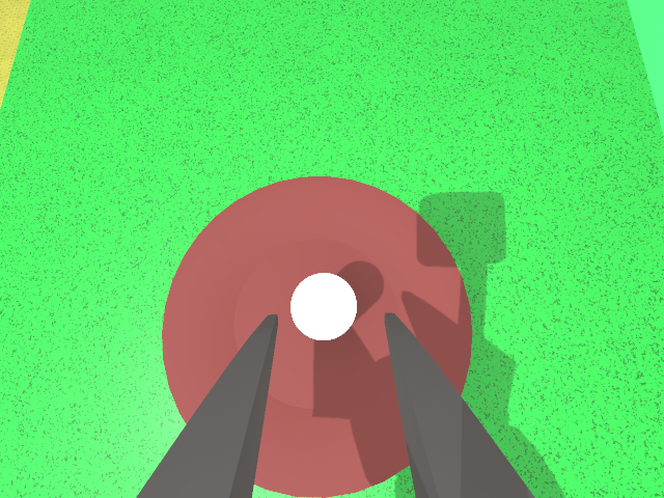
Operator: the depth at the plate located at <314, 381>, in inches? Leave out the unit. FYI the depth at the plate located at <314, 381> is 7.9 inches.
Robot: 7.9
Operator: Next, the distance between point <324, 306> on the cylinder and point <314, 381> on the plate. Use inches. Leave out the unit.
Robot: 3.2
